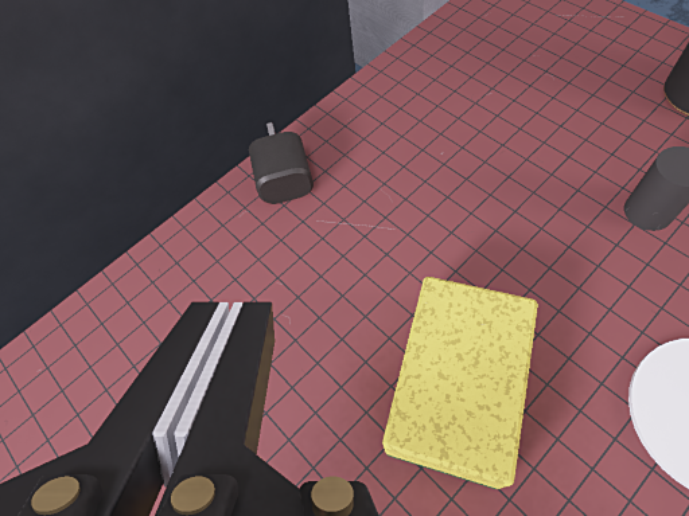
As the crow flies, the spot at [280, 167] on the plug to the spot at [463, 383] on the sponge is 18.6 cm.
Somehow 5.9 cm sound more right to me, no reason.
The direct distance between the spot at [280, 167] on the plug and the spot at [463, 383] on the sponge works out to 18.6 cm.
